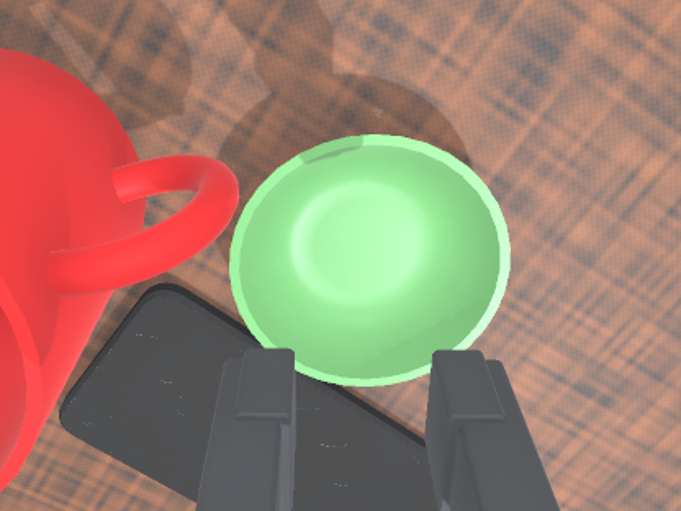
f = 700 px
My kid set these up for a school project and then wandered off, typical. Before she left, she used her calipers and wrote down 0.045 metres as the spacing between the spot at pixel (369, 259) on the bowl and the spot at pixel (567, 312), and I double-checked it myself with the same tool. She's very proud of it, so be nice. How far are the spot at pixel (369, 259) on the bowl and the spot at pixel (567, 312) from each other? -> 0.045 metres
